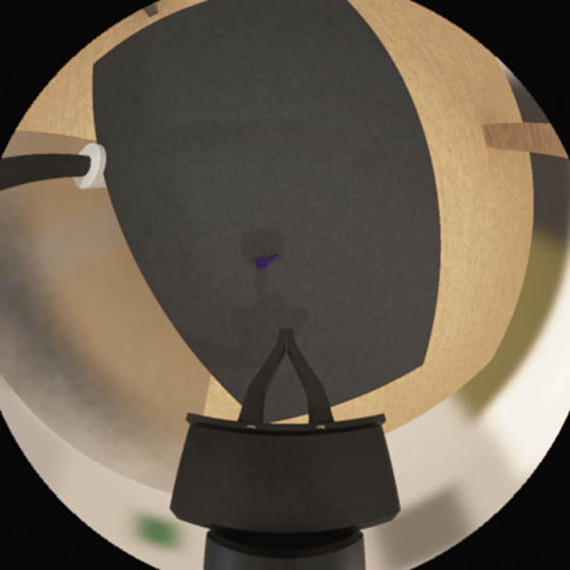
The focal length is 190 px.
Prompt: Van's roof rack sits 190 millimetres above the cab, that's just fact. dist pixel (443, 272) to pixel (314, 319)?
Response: 1545 millimetres

